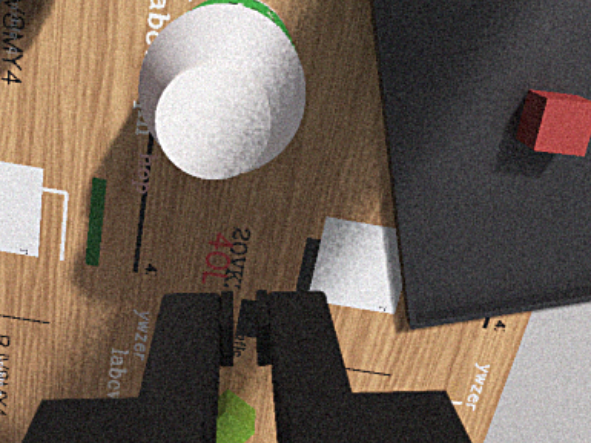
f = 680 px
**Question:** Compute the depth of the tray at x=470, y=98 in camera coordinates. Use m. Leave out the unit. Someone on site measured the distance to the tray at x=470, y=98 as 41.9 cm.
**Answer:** 0.419

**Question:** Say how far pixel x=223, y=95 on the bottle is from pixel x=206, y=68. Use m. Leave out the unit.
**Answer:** 0.01

